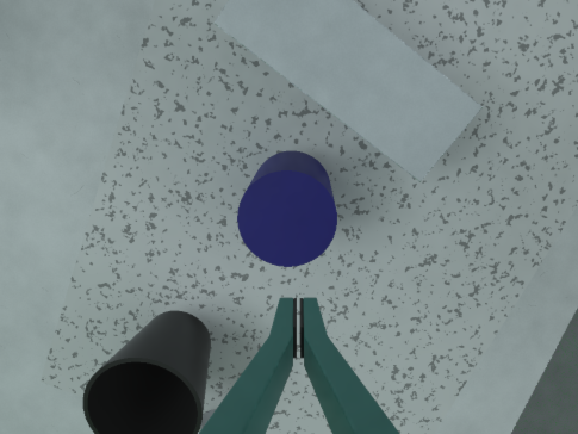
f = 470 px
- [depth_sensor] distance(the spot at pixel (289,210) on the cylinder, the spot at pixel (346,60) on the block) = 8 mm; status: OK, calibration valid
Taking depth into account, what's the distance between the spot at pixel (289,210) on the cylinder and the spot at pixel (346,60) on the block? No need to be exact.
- Roughly 8 cm. The 8 mm figure must have the wrong number or unit.
